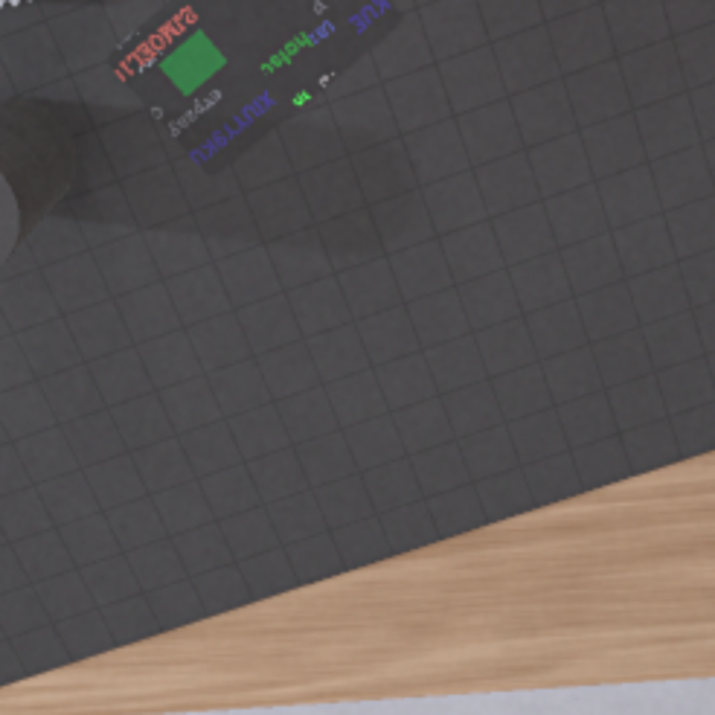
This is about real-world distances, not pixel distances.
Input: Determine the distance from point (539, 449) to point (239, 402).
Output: It's about 11 cm.
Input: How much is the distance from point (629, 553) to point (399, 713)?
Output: roughly 104 cm
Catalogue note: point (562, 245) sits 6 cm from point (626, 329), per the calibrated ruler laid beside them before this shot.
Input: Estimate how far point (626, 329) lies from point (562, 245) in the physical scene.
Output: Straight line: 6 cm.
